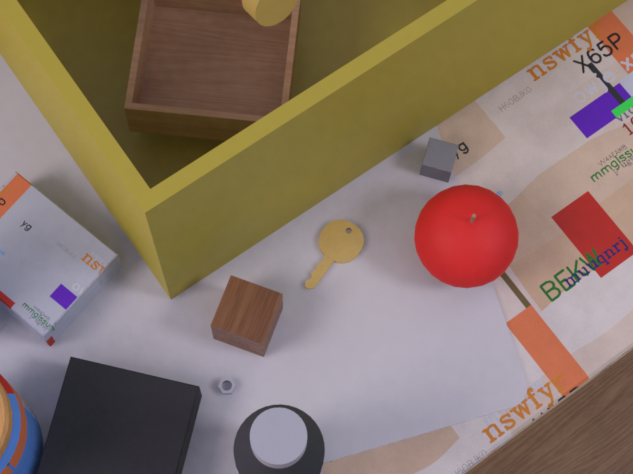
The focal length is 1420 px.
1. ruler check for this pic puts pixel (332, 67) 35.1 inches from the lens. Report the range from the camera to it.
35.1 inches
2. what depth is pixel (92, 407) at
31.4 inches
